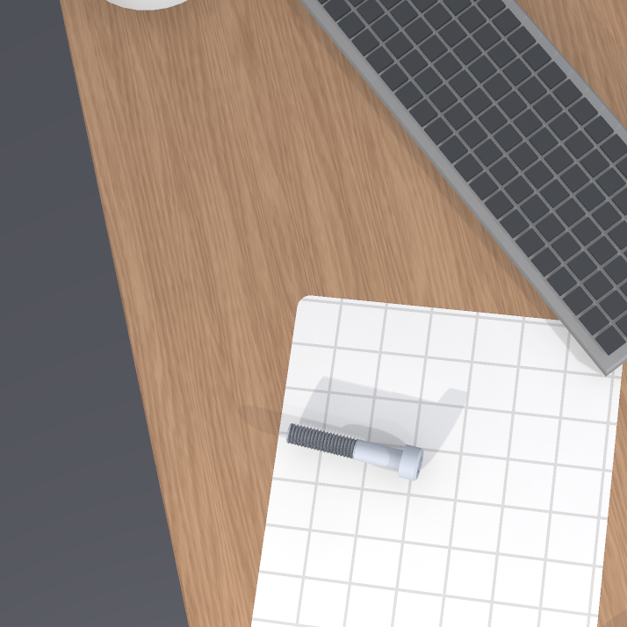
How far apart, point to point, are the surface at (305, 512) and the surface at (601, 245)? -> 0.297 meters
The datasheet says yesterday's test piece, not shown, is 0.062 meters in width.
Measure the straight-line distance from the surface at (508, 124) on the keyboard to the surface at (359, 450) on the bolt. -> 0.274 meters
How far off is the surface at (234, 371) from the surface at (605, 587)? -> 0.32 meters
